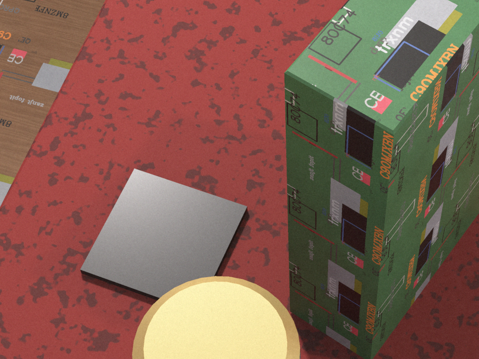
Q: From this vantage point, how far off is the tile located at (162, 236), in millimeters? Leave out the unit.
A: 575
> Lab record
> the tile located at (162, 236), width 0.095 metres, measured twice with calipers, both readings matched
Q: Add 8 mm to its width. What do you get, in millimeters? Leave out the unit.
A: 103
